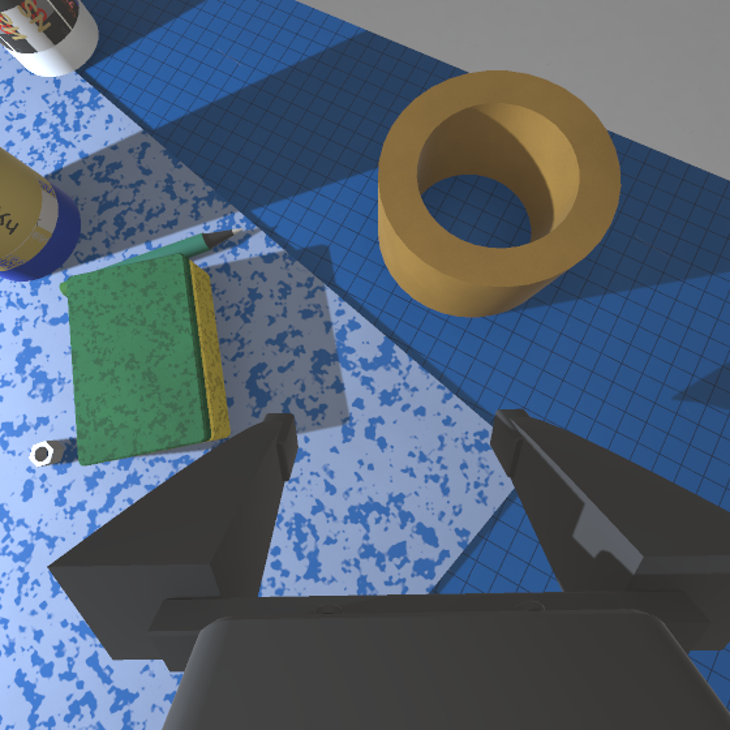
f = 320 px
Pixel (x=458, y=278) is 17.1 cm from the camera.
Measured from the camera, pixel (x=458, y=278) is 17.1 cm away.
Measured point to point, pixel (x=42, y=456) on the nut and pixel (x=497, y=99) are 37 cm apart.
